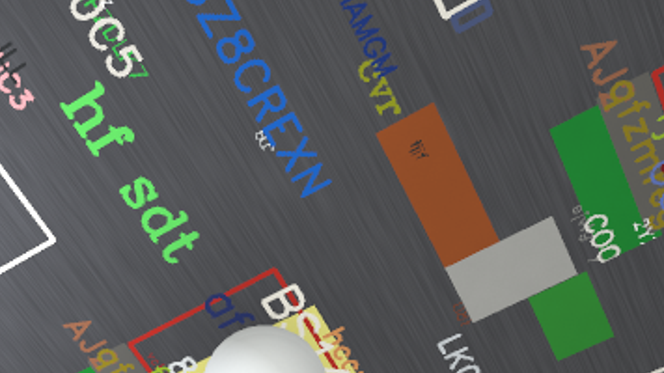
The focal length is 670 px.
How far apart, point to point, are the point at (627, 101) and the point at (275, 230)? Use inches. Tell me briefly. Around 4.7 inches, point to point.
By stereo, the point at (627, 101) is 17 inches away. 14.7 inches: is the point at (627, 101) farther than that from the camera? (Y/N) Y
